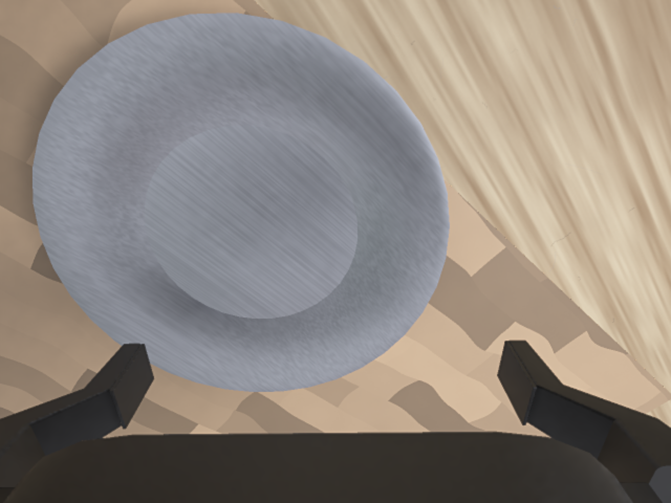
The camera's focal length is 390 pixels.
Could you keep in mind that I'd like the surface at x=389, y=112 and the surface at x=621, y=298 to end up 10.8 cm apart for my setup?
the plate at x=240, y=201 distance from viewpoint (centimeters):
15.2
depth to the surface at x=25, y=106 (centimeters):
13.9
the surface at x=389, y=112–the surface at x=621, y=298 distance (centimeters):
14.2
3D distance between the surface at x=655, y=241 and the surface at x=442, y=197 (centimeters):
10.3
